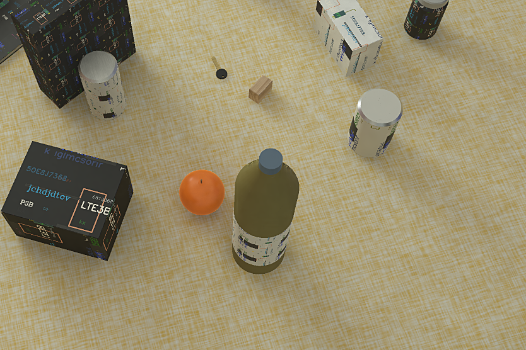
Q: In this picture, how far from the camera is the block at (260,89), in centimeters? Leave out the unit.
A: 128.1
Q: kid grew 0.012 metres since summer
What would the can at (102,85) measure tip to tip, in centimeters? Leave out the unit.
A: 12.6
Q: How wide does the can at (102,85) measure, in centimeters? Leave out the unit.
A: 6.4
